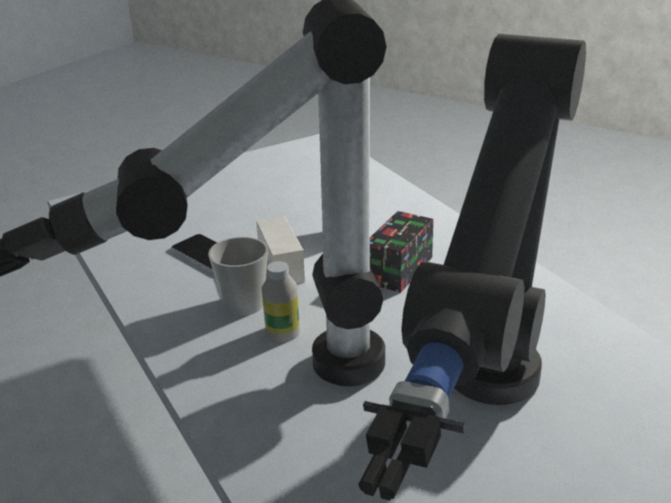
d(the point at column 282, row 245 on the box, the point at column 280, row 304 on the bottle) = 17.8 cm
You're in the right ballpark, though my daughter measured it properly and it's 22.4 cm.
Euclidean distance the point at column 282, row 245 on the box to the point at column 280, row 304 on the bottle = 22.4 cm
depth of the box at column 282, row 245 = 166.1 cm
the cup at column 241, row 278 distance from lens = 152.8 cm
